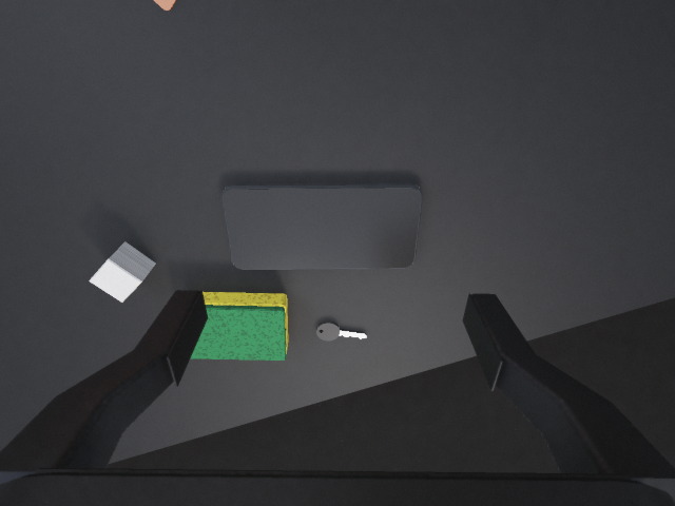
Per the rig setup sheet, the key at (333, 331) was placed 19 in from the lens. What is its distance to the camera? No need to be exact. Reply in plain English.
The depth is 19 in.
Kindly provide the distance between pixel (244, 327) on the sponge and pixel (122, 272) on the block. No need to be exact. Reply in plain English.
It comes to 5 in.
